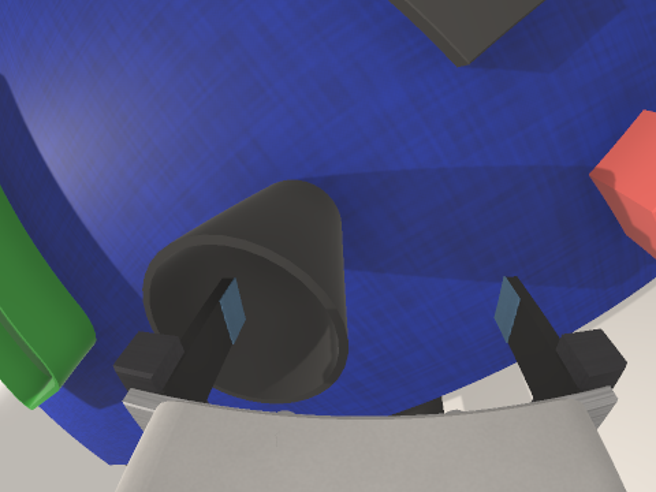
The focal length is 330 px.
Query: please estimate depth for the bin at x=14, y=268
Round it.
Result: around 20 cm
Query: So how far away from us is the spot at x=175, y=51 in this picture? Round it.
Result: around 14 cm
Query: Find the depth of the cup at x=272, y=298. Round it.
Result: around 16 cm
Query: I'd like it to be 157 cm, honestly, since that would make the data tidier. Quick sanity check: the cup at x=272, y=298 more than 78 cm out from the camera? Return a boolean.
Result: false
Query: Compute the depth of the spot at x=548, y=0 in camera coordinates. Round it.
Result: around 10 cm
